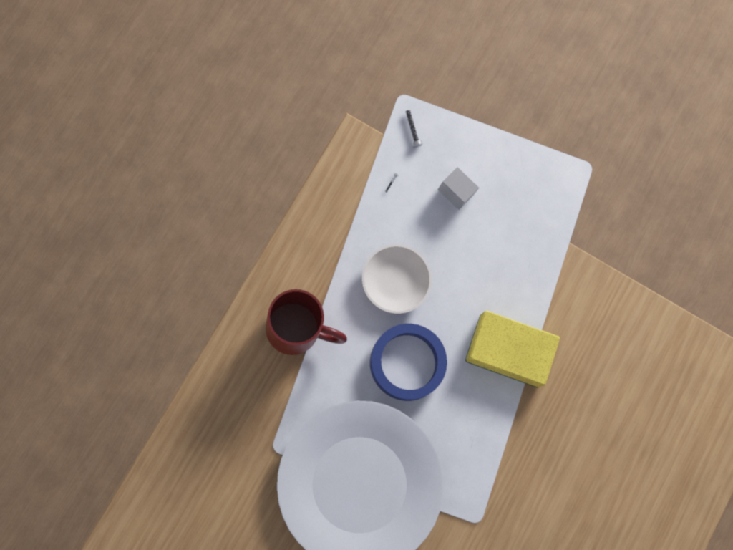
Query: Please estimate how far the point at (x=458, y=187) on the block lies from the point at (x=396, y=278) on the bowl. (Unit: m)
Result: 0.15 metres.
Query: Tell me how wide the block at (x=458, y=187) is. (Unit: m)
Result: 0.04 metres.
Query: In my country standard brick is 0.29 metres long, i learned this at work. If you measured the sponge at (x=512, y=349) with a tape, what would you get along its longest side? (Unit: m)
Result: 0.11 metres.
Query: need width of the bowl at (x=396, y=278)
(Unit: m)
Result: 0.09 metres.
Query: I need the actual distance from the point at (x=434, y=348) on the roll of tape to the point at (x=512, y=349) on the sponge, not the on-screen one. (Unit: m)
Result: 0.1 metres.
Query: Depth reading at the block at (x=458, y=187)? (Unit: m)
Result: 1.62 metres.
